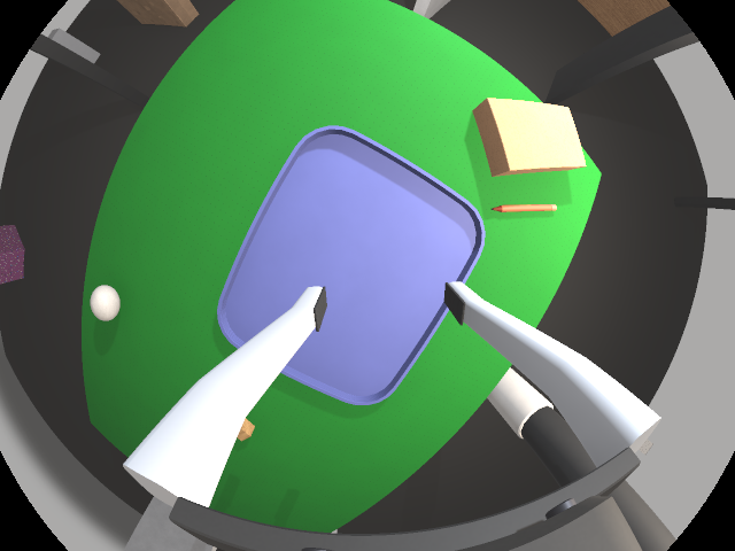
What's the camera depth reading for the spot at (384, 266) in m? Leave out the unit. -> 0.294
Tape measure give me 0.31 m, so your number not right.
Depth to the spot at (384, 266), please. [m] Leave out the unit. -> 0.31
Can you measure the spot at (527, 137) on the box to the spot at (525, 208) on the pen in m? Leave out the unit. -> 0.102
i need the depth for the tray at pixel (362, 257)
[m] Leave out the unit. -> 0.306
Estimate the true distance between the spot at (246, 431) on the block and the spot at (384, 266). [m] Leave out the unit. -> 0.333
